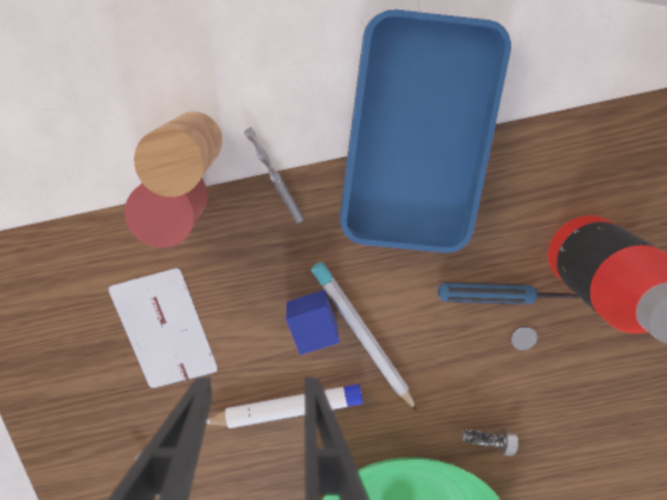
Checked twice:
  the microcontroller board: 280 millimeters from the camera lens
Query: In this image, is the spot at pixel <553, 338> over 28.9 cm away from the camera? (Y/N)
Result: Y.
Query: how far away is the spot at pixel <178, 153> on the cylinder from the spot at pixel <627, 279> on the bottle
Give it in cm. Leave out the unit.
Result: 25.4
